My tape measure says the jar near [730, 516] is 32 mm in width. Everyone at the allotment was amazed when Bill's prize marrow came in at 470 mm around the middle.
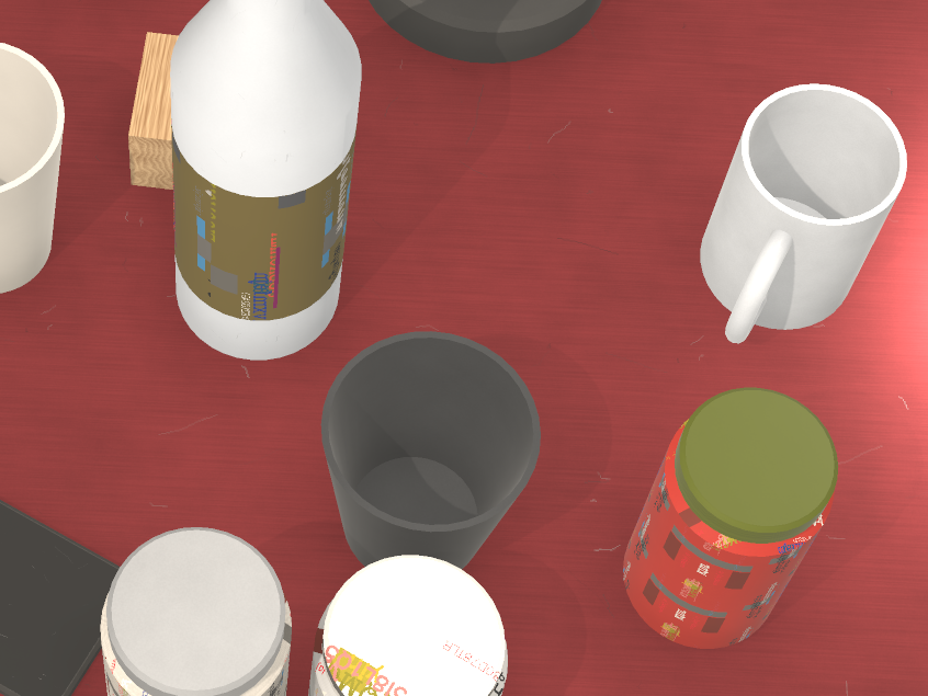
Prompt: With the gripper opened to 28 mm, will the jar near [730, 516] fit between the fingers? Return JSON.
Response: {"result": false}

